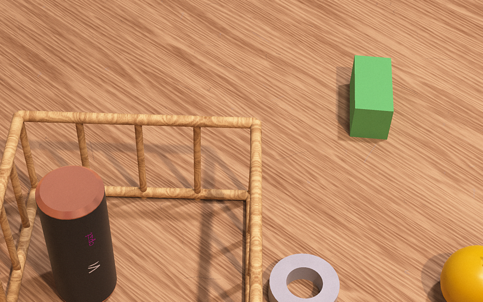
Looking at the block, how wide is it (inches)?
1.8
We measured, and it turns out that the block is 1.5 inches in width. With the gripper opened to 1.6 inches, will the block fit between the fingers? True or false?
true
